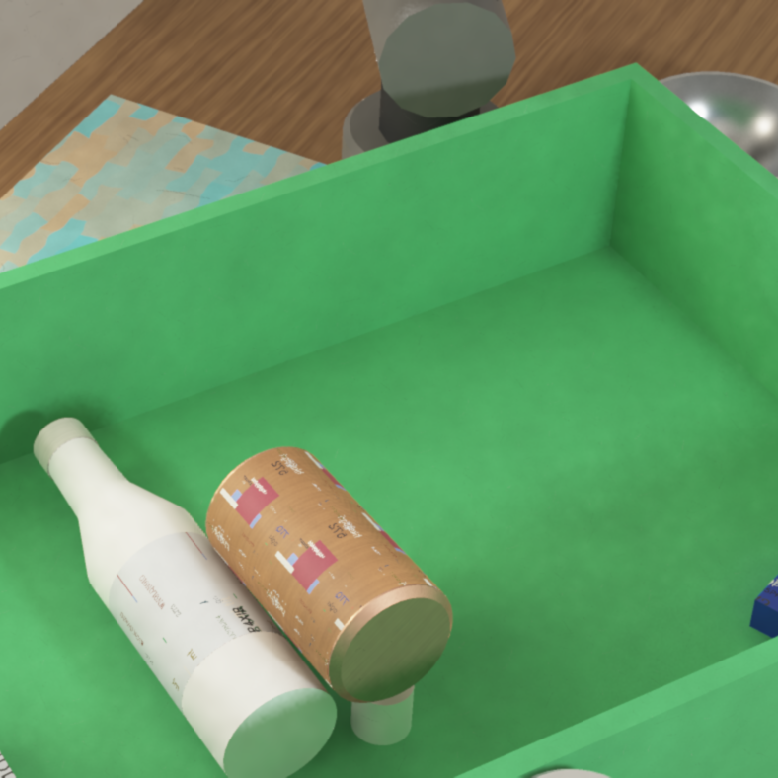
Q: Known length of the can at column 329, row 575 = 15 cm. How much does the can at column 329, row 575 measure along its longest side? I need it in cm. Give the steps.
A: Actual size: about 15.0 cm (given)
So the length is 15.0 cm.
